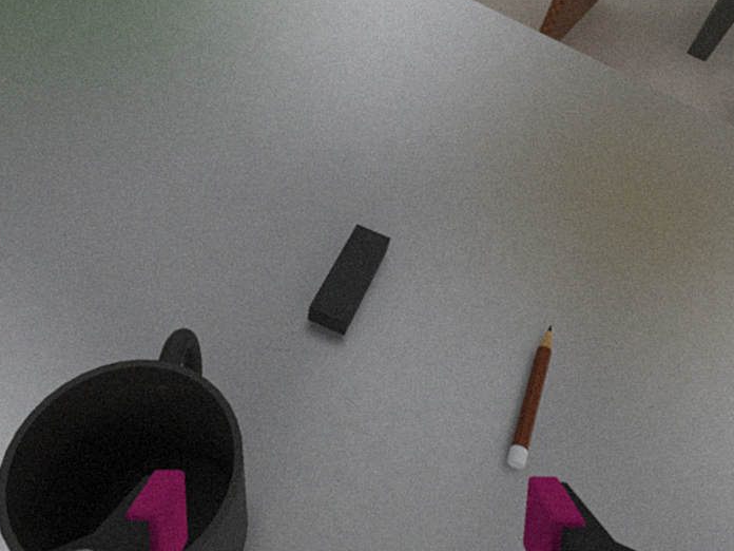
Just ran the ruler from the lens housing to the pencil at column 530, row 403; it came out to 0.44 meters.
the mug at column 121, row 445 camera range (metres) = 0.336
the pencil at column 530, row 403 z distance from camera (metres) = 0.44
